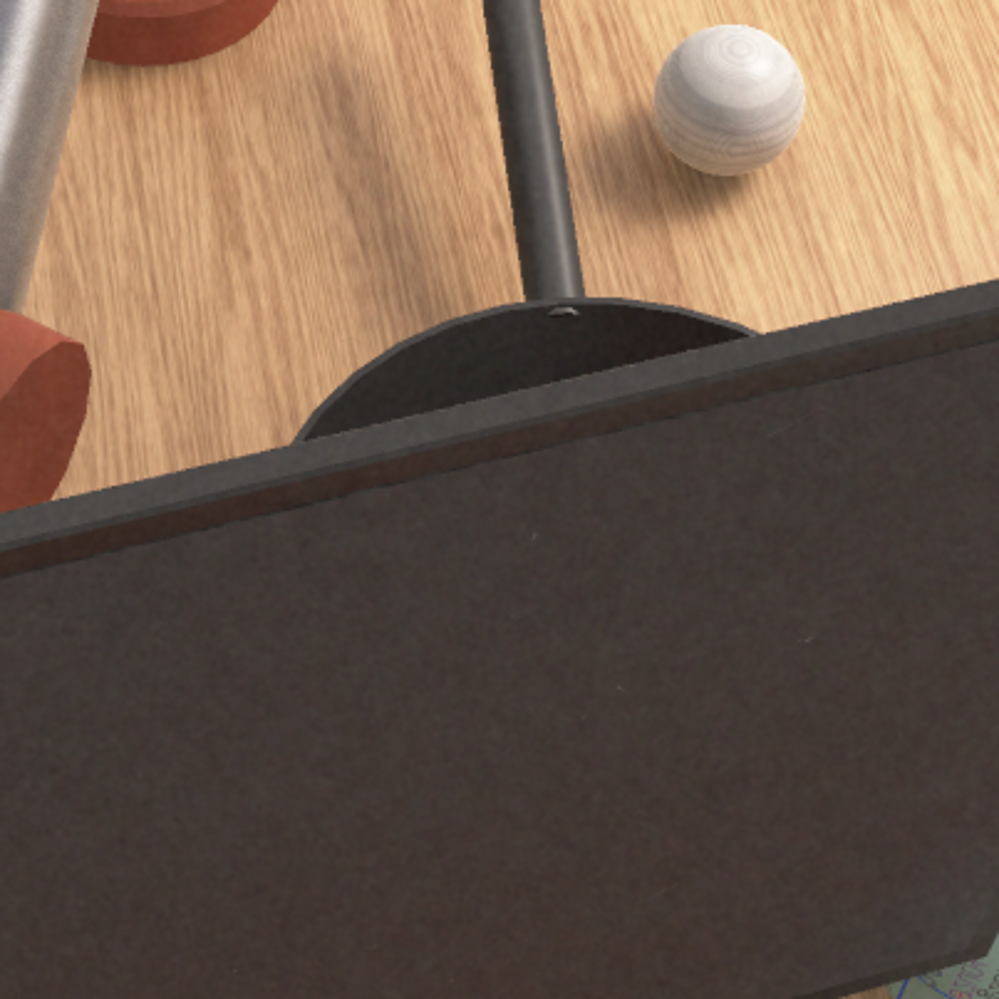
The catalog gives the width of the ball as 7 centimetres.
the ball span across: 7 centimetres
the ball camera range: 136 centimetres
